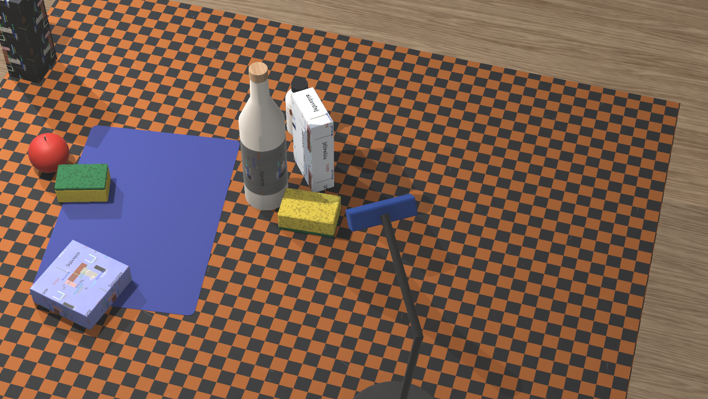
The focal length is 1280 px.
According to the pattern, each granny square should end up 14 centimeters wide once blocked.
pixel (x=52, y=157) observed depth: 222 centimeters
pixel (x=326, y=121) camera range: 213 centimeters
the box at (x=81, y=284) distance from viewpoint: 206 centimeters
